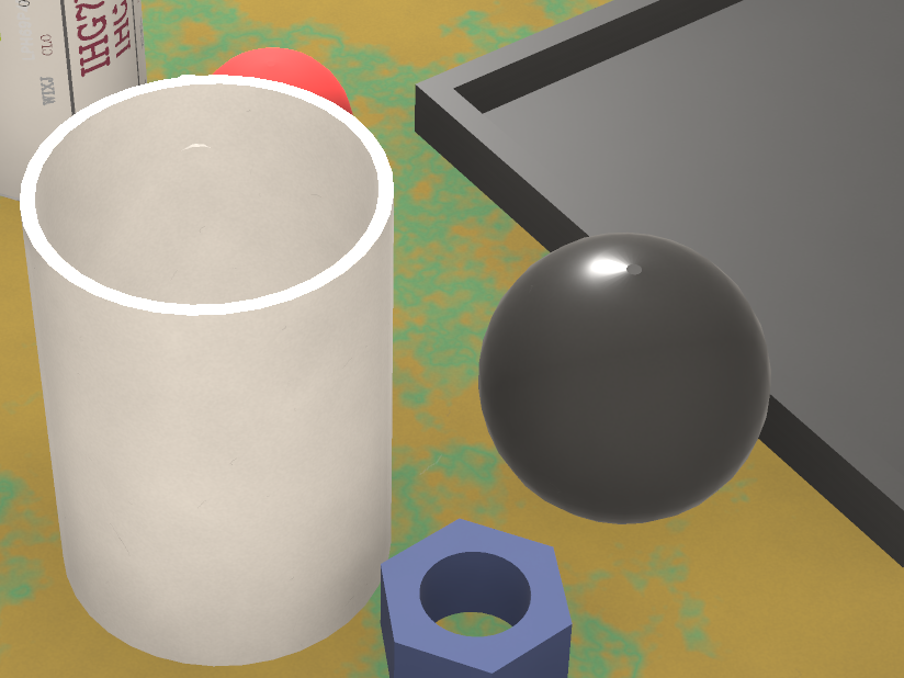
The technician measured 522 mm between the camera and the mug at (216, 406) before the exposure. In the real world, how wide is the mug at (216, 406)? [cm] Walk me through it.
Depth: about 52.2 cm (as stated)
Edges: (41, 370), (392, 370)
Apparent size = 392 - 41 = 351 px
Focal length: about 2480 px
Actual size = depth * apparent size / focal length = 52.2 * 351 / 2480 = 7.4 cm
